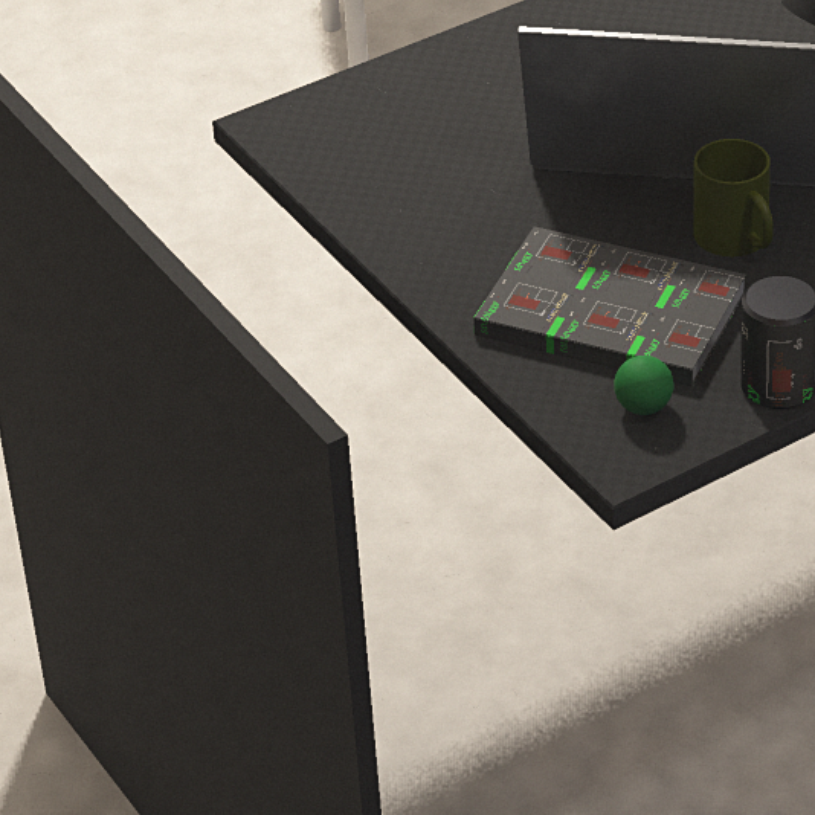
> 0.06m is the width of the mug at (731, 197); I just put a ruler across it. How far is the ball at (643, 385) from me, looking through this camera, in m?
2.33
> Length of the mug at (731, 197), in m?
0.09
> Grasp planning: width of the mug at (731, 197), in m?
0.06
